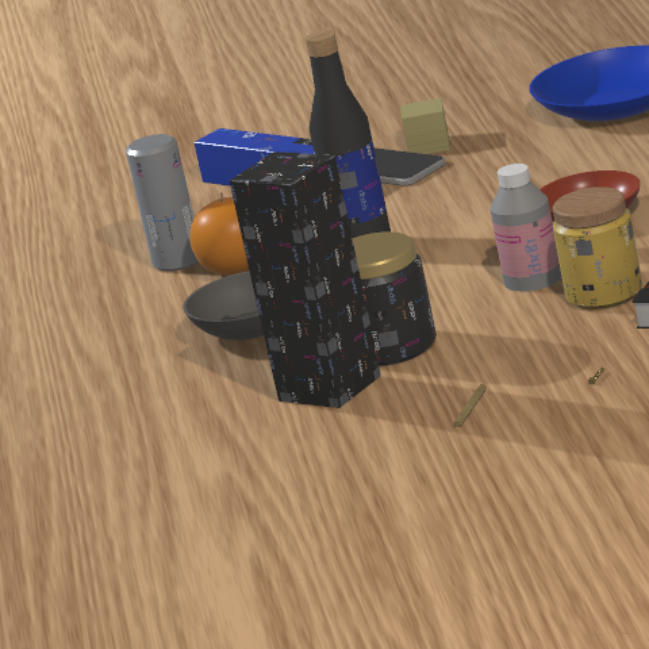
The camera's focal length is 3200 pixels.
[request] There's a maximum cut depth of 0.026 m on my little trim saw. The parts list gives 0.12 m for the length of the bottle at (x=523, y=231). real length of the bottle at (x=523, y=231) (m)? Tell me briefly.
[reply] Based on your figure, 0.12 m.
